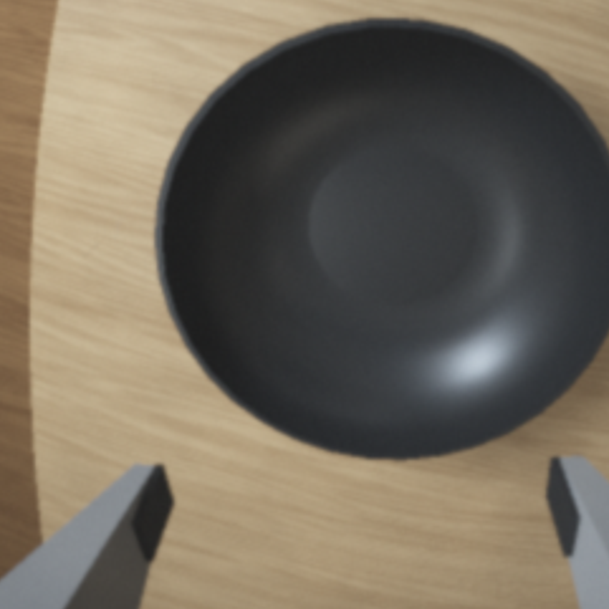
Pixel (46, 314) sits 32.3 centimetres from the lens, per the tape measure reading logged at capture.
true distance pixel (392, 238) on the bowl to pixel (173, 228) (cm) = 9.1
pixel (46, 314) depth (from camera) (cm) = 32.3
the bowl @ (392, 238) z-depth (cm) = 27
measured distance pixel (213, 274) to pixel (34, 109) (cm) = 87
